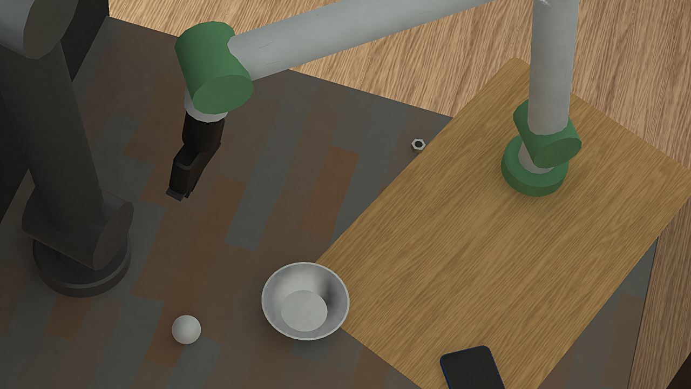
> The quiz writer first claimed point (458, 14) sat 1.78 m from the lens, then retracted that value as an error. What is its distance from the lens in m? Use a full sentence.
Relative to the camera, point (458, 14) sits at a depth of 3.3 m.
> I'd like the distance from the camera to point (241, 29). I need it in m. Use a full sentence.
The camera depth at point (241, 29) is 3.22 m.
